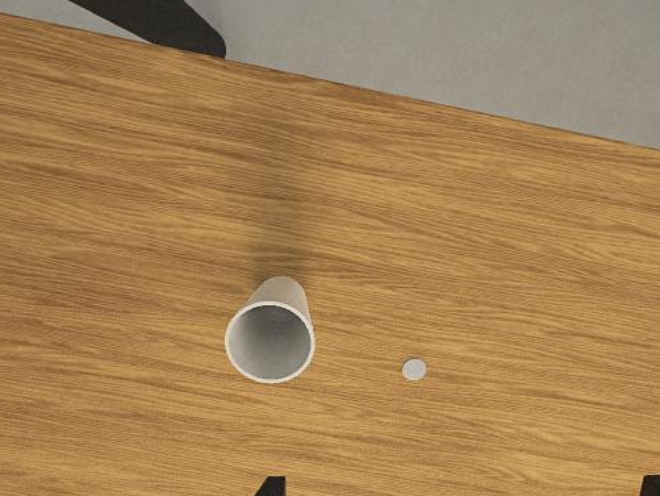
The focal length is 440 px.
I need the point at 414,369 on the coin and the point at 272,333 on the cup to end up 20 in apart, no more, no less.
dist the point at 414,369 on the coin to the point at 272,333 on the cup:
6 in.
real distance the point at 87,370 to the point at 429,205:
14 in.
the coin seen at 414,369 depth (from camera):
17 in.
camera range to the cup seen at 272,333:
16 in.
